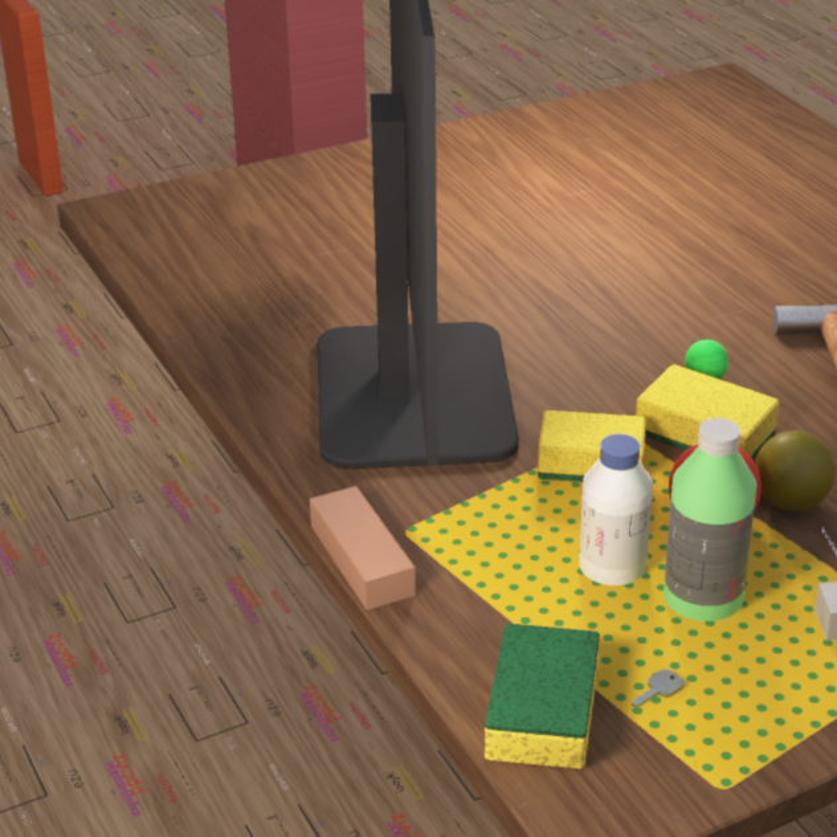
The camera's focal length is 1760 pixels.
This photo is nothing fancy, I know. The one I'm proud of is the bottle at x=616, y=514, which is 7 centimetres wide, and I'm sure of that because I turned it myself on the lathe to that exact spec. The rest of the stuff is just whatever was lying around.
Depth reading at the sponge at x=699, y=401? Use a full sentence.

The sponge at x=699, y=401 sits 204 centimetres from the camera.

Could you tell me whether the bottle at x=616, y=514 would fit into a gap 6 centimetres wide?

no

